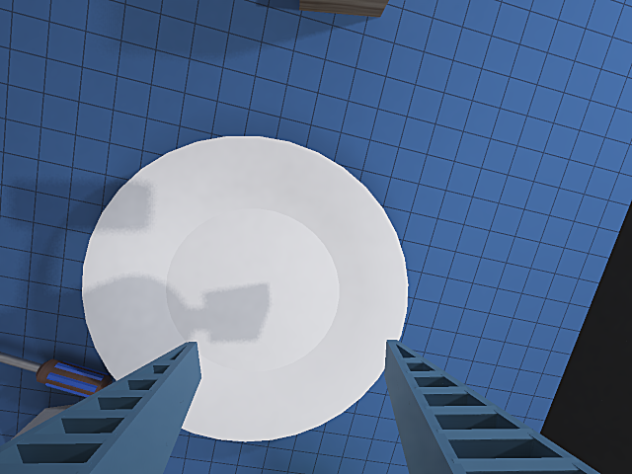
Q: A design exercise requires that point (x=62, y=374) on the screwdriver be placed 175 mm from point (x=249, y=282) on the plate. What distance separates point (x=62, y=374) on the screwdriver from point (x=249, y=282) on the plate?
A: Just about 155 mm.
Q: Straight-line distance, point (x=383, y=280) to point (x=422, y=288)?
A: Just about 43 mm.
